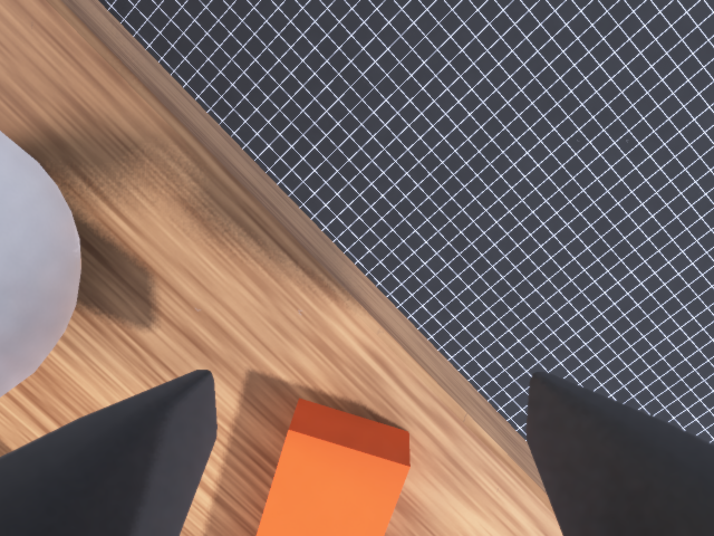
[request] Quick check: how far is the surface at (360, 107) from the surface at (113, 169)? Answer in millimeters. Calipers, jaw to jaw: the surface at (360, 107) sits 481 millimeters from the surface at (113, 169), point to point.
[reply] 481 millimeters
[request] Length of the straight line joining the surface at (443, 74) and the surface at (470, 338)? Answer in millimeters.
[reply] 276 millimeters
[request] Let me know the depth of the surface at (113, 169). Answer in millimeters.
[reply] 104 millimeters
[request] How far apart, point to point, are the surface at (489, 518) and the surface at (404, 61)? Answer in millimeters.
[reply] 497 millimeters
